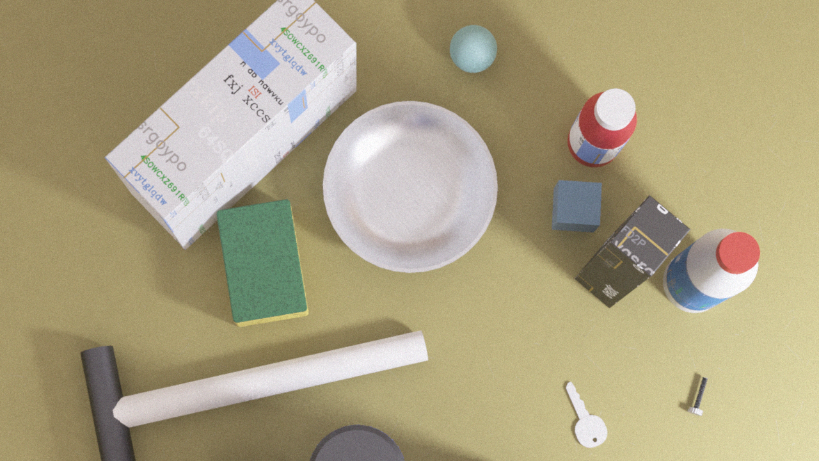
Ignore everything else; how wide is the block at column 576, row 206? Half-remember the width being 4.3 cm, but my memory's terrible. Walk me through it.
Depth ≈ 130.8 cm
Endpoints: (552, 205), (600, 207)
Apparent size = √((600 − 552)² + (207 − 205)²) = 48 px
Focal length ≈ 1600 px
Actual size = depth × apparent size ÷ focal length = 130.8 × 48 ÷ 1600 = 3.9 cm
